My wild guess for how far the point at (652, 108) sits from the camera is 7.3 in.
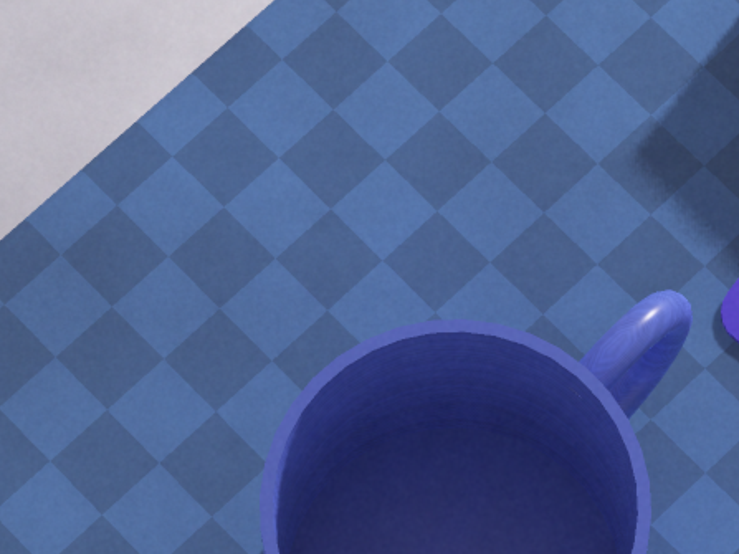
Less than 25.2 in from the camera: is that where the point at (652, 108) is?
no
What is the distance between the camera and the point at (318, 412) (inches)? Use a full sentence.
Seen from the camera, the point at (318, 412) lies at a depth of 36.5 in.
